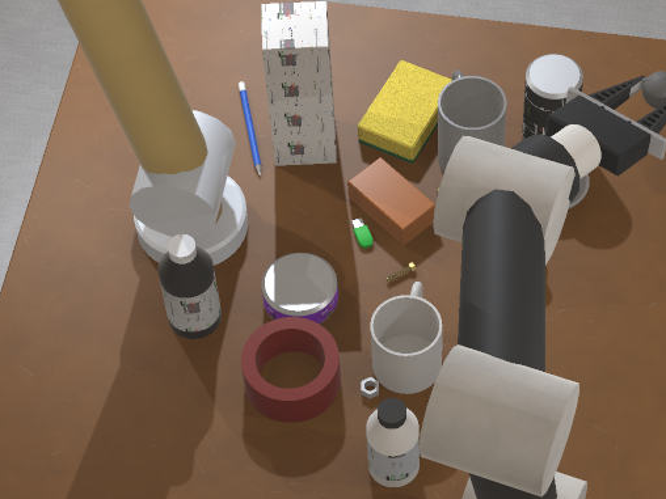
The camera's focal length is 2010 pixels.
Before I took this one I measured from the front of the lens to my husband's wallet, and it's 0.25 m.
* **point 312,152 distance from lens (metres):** 2.37
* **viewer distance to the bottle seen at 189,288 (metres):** 2.17
